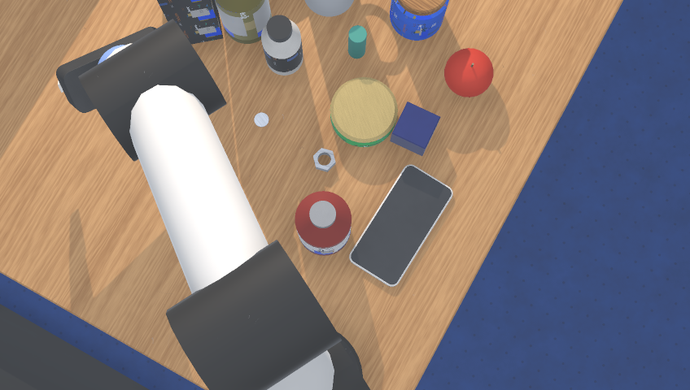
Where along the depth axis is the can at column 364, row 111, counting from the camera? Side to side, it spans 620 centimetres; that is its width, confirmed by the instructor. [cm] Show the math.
620 centimetres can't be right, so I'll go by the picture.
True size ≈ 8.4 cm
Edge pixels: (330, 112), (397, 112)
Apparent size = 397 − 330 = 67 px
Focal length ≈ 1000 px
Distance = focal length × true size / apparent size = 1000 × 8.4 / 67 = 125.4 cm
